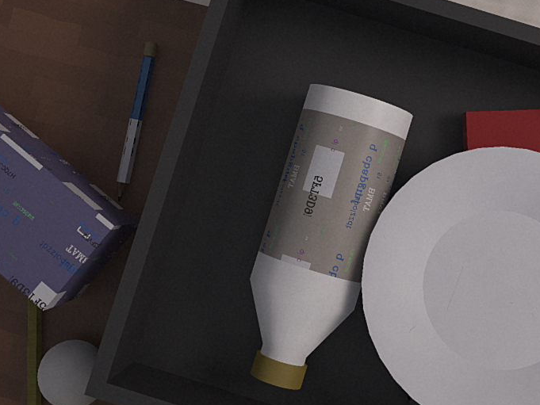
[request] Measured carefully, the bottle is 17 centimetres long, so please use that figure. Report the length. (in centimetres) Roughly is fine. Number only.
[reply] 17
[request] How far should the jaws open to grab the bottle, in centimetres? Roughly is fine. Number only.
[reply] 6
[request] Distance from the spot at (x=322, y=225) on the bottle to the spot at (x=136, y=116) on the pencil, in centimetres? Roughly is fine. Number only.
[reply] 15
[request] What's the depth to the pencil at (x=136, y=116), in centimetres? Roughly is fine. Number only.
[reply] 62
